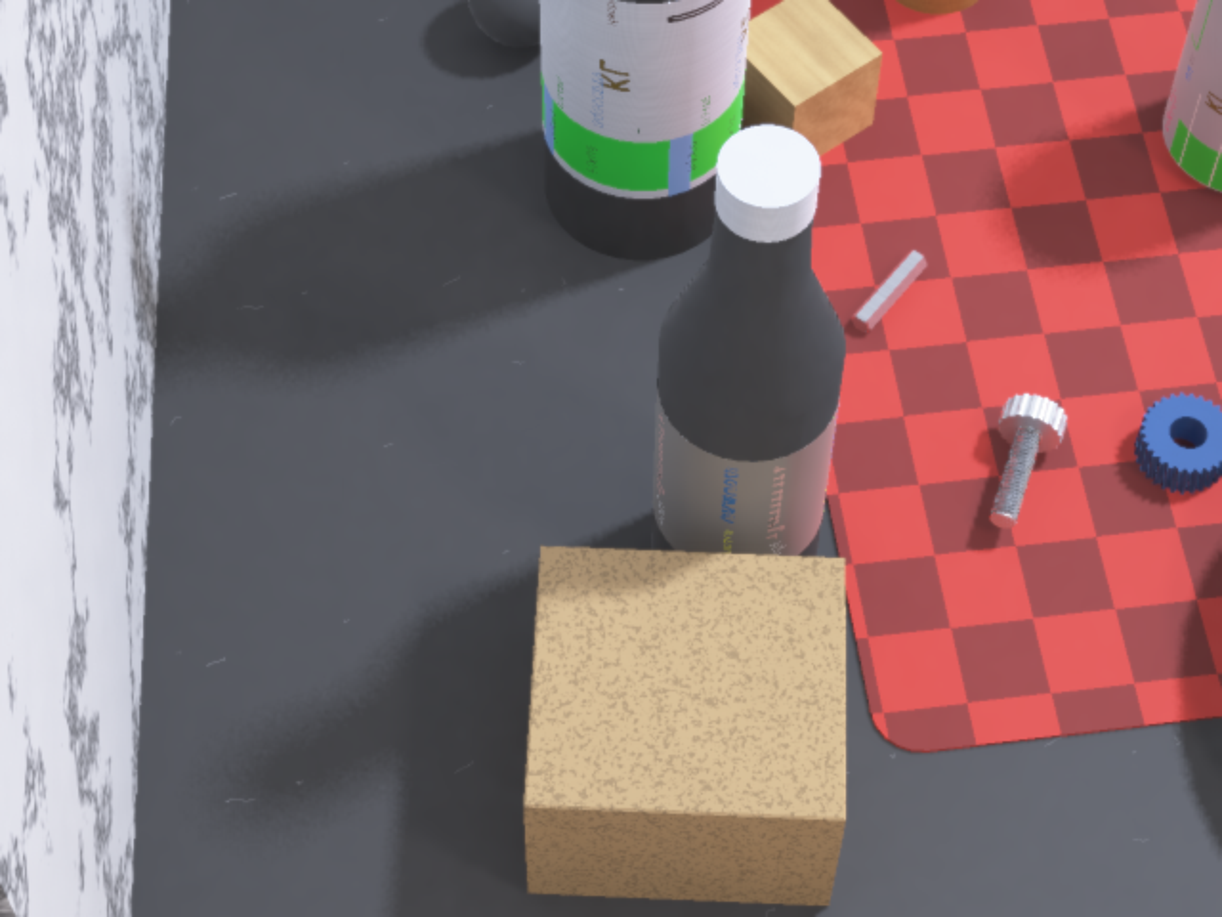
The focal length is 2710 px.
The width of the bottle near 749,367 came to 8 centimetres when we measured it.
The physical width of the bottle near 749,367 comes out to 8 centimetres.
